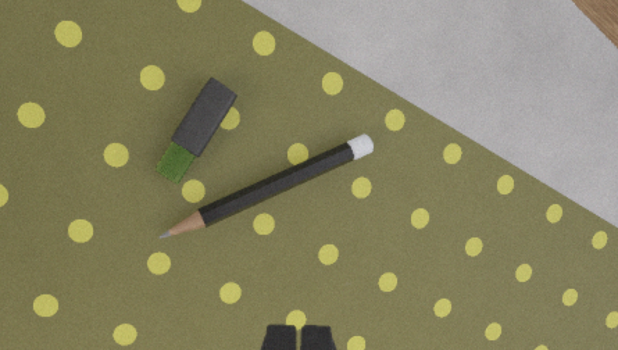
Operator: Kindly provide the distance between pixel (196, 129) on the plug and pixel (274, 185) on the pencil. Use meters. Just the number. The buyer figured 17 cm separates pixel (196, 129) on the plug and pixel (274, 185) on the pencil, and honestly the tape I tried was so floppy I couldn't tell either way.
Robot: 0.043
